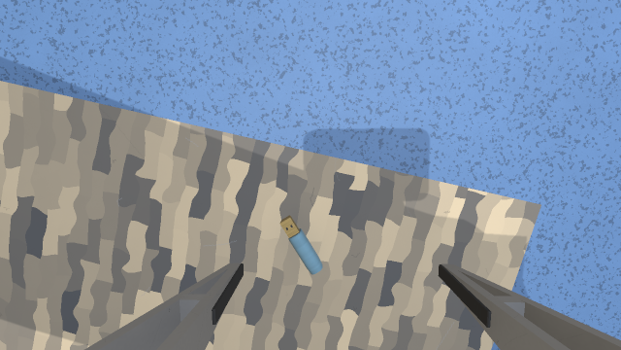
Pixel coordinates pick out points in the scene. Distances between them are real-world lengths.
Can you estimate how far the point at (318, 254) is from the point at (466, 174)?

11.5 centimetres

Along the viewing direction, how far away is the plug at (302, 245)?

17 centimetres

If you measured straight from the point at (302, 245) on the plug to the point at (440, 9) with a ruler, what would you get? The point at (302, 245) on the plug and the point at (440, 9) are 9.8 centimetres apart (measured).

9.8 centimetres

